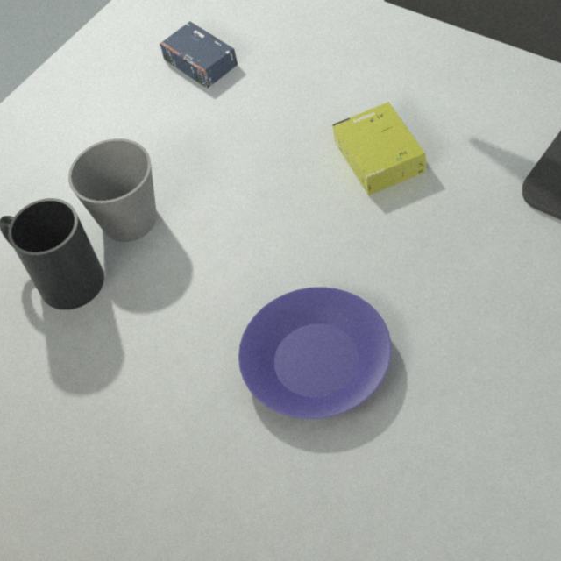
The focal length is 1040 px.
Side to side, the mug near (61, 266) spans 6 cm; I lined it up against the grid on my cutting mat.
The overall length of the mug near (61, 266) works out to 10.2 cm.
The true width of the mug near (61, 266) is 6 cm.
